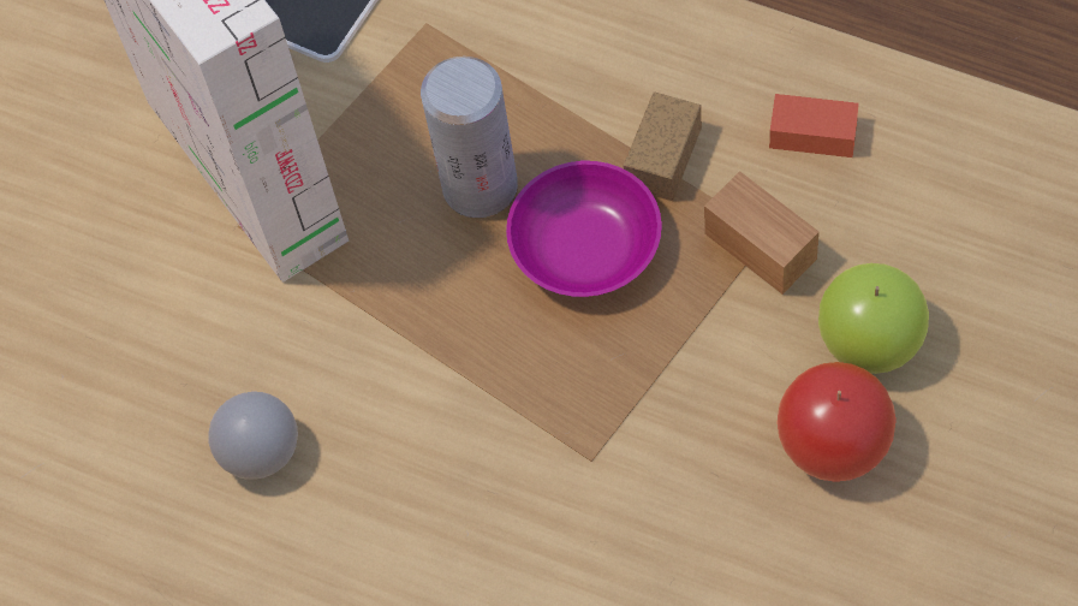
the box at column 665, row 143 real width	0.04m
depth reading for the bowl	1.54m
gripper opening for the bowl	0.11m
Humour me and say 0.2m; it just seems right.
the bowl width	0.11m
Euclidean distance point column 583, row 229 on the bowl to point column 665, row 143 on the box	0.08m
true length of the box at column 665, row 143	0.07m
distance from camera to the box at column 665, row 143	1.55m
